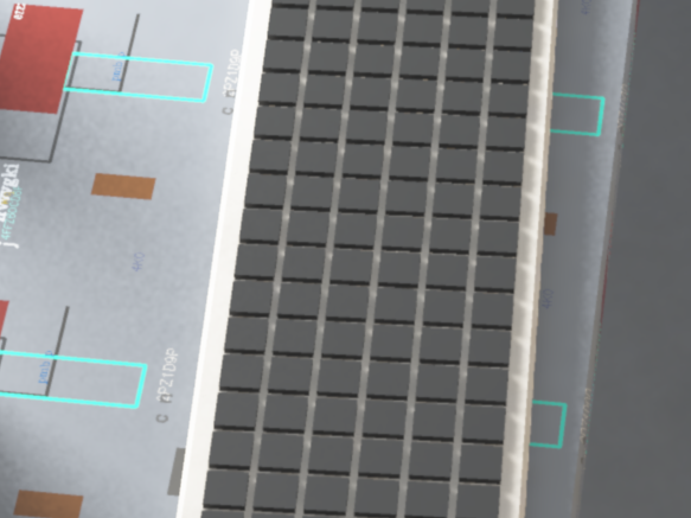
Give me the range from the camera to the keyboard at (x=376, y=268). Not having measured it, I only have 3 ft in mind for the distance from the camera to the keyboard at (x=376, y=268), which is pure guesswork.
About 4.9 ft.
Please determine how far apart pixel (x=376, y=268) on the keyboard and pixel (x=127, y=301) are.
About 0.3 ft.
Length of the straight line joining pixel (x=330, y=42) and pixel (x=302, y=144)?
About 0.2 ft.
